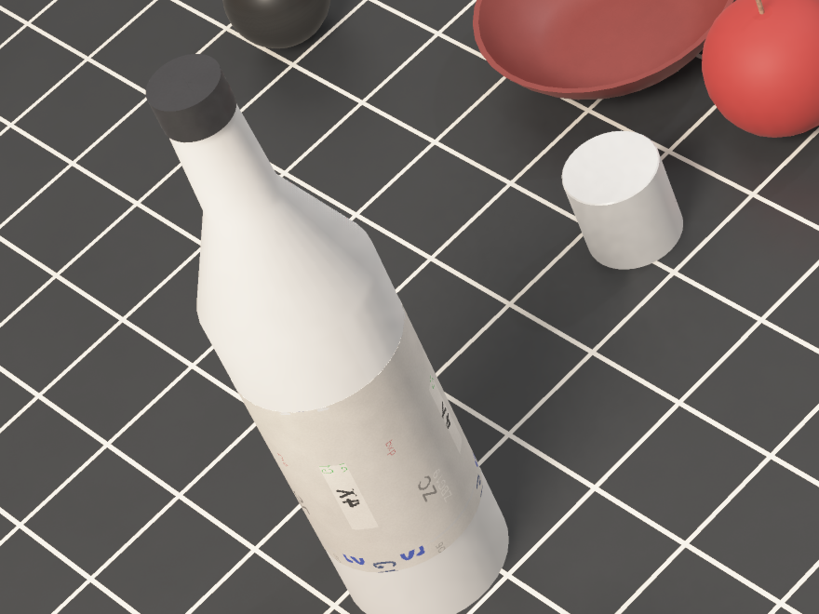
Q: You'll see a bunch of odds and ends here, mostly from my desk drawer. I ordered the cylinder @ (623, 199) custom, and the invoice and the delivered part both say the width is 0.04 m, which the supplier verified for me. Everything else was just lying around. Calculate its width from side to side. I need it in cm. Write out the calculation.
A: True size = 4.0 cm (as stated)
Answer: 4.0 cm
